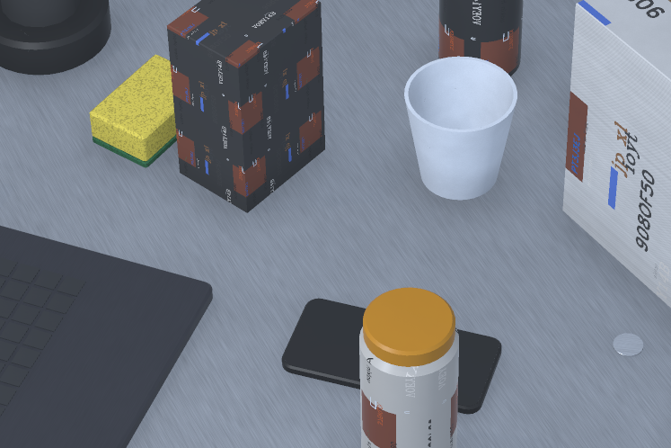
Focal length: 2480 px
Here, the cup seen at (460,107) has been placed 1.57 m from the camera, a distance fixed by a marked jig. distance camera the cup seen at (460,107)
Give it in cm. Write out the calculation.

Depth ≈ 157.0 cm (given)
No estimate is needed, so the answer is 157.0 cm.
